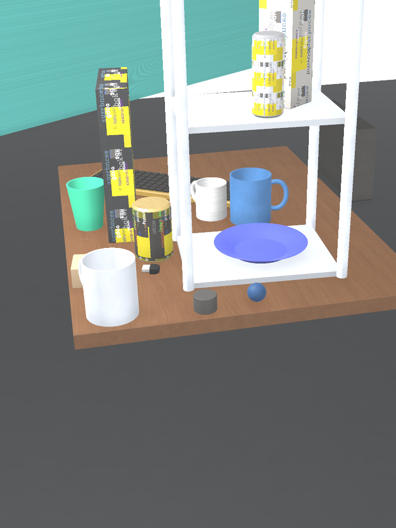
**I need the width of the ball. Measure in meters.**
0.03 m

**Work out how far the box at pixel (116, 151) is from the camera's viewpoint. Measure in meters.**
1.47 m

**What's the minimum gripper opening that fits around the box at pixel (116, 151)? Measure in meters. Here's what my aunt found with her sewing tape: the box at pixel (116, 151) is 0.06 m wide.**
0.06 m

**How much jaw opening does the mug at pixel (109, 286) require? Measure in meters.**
0.09 m

